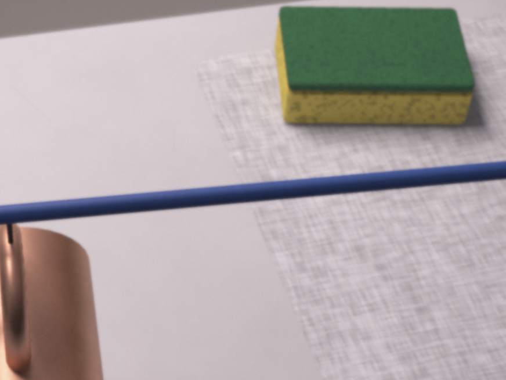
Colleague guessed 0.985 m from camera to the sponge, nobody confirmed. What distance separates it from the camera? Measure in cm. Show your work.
Actual span ≈ 11.0 cm
Edges: (276, 64), (470, 65)
Span in the image = √((470 - 276)² + (65 - 64)²) = 194 px
Focal length ≈ 1370 px
Depth = focal length · actual span / span in the image = 1370 · 11.0 / 194 = 77.7 cm
